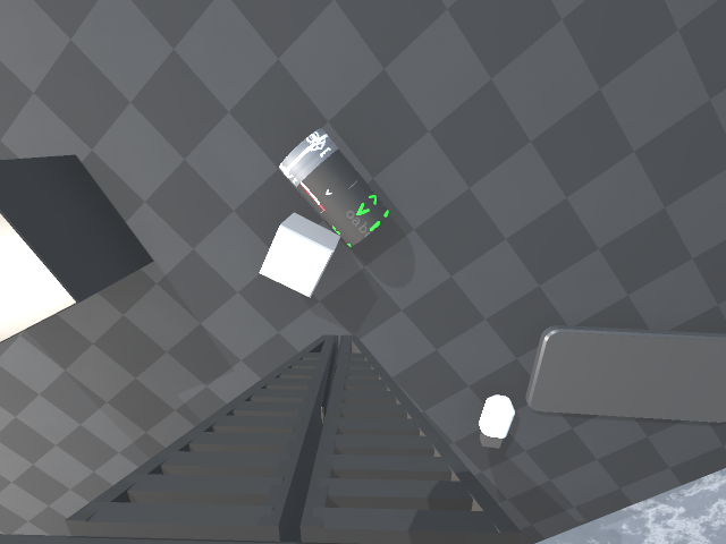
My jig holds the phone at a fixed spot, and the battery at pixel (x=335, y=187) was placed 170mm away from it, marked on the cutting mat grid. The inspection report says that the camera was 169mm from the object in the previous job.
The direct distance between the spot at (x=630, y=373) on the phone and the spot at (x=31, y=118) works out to 390mm.
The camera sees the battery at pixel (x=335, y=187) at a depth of 170mm.
